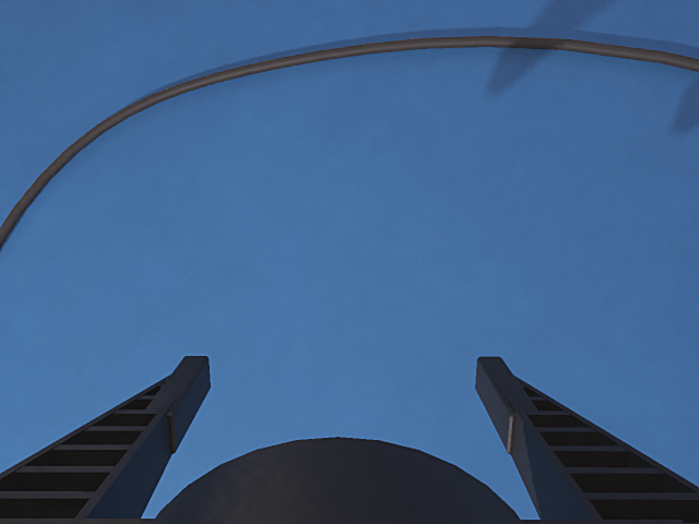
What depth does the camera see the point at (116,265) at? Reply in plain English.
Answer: Estimated at 25.1 cm.
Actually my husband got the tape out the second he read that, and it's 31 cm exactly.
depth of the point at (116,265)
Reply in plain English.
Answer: The depth is 31 cm.
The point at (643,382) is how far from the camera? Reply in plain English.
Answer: The camera is 24.5 cm from the point at (643,382).
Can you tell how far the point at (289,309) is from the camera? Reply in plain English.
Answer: The camera is 28.4 cm from the point at (289,309).
